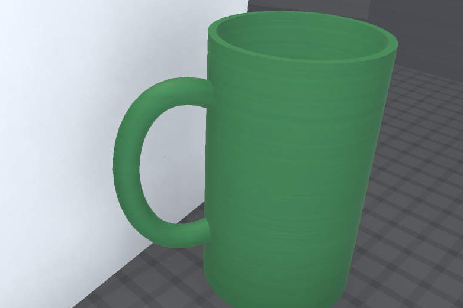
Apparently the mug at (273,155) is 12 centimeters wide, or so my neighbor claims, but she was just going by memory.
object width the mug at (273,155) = 9.3 centimeters
